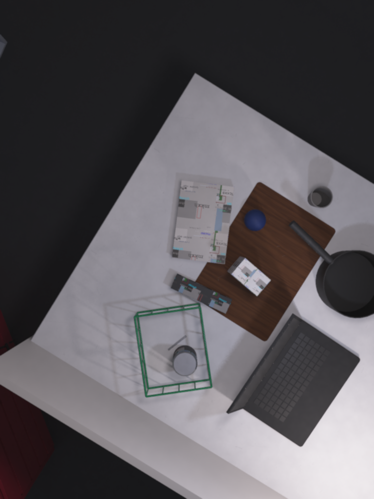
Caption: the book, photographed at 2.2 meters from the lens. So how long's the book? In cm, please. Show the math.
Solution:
Distance from the camera ≈ 220.0 cm, as given
Edge pixels: (198, 260), (207, 183)
Size in pixels = √((207 - 198)² + (260 - 183)²) = 78 px
Focal length ≈ 600 px
Actual size = distance from the camera × size in pixels / focal length = 220.0 × 78 / 600 = 28.6 cm
